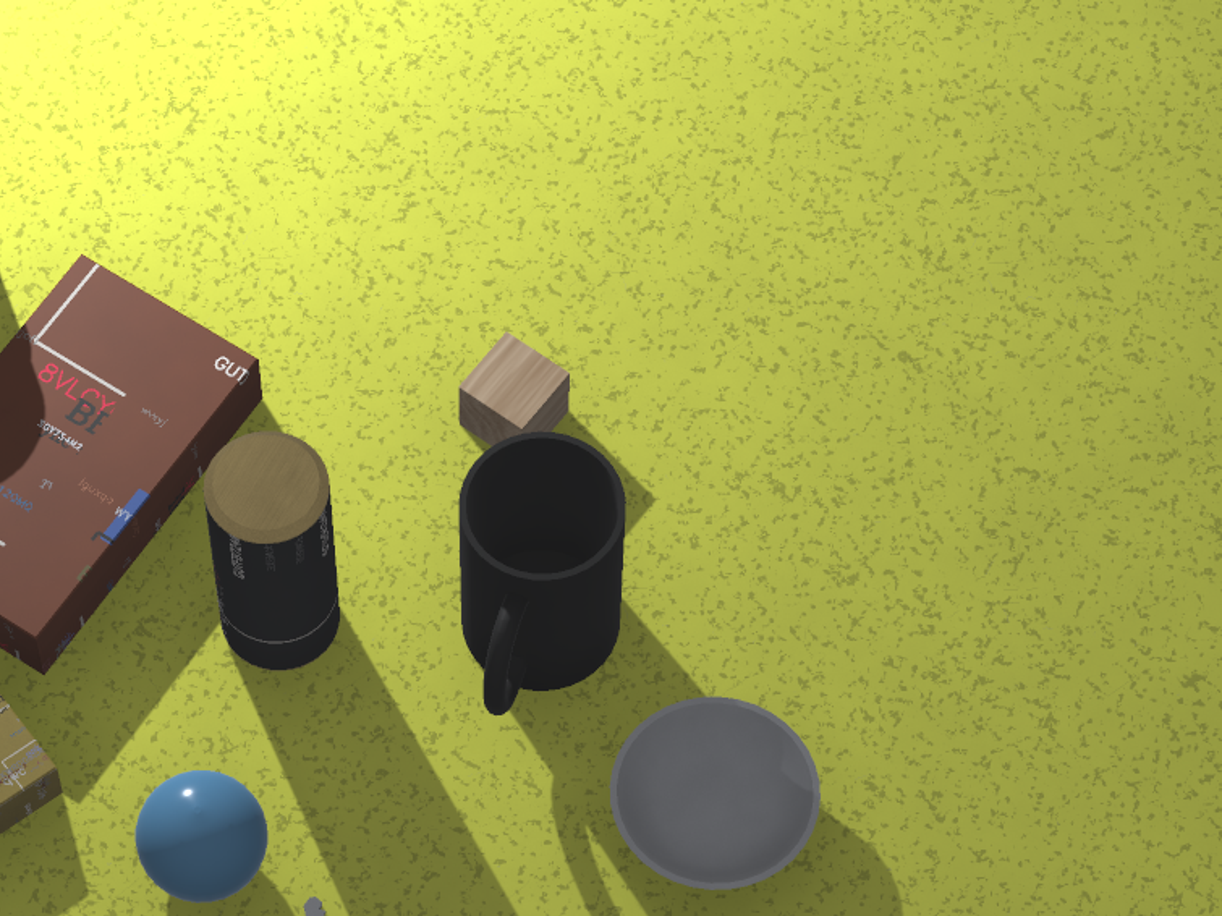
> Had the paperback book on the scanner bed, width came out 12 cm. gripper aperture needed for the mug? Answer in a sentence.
In reality, the mug is 7 cm wide.
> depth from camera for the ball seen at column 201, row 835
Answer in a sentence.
The camera sees the ball seen at column 201, row 835 at a depth of 189 cm.
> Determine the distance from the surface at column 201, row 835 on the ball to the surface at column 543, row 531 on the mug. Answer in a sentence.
A string stretched from the surface at column 201, row 835 on the ball to the surface at column 543, row 531 on the mug would measure 22 cm.
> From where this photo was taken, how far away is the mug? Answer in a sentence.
Relative to the camera, the mug sits at a depth of 199 cm.
